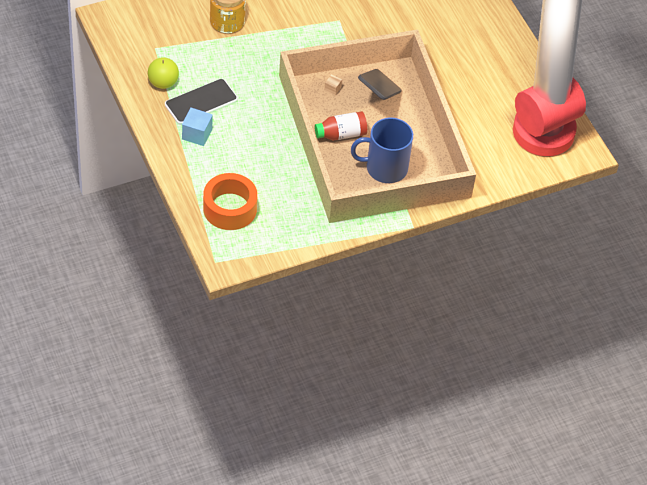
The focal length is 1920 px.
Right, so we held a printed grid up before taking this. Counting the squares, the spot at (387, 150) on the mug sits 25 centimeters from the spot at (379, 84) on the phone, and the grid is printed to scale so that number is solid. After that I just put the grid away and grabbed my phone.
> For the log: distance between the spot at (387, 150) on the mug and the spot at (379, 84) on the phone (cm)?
25 centimetres.
